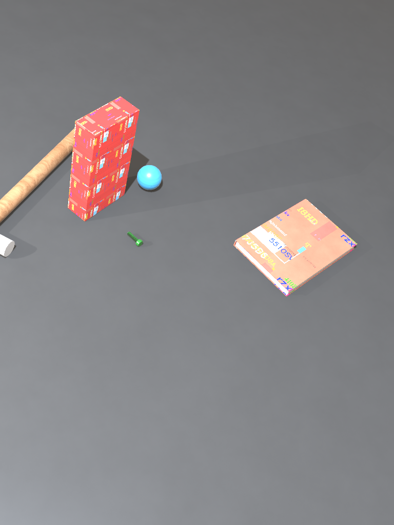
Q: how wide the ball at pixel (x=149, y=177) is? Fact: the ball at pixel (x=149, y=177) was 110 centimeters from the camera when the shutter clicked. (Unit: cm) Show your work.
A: Depth = 110.0 cm (as stated)
Opposite edges: (137, 177), (161, 177)
Apparent span = 161 - 137 = 24 px
Focal length ≈ 650 px
Actual span = depth × apparent span / focal length = 110.0 × 24 / 650 = 4.1 cm
